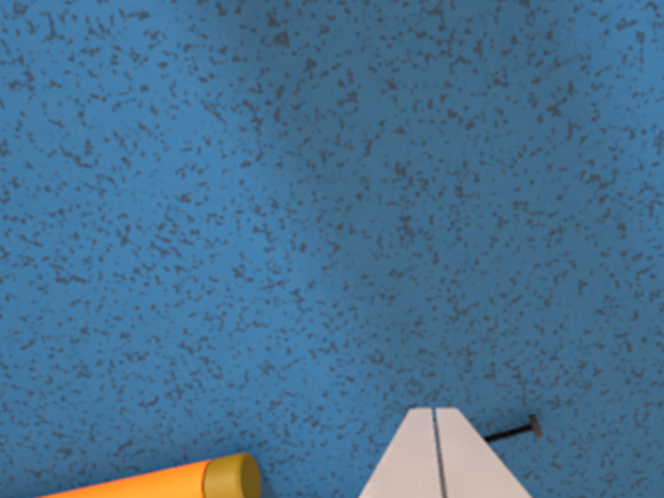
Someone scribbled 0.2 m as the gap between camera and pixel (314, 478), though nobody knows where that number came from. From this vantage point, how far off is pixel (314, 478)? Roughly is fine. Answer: The scene depth at pixel (314, 478) is 0.18 m.
